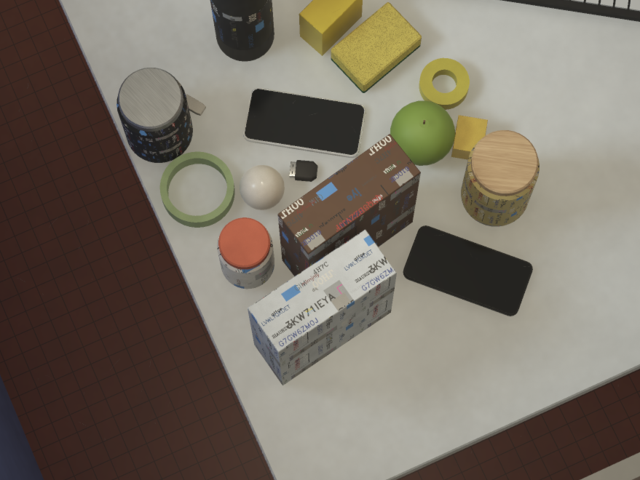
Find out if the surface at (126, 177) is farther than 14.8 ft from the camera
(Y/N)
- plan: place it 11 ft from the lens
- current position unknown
N
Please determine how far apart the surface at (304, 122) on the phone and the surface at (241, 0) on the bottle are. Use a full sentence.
From the surface at (304, 122) on the phone to the surface at (241, 0) on the bottle it is 0.7 ft.
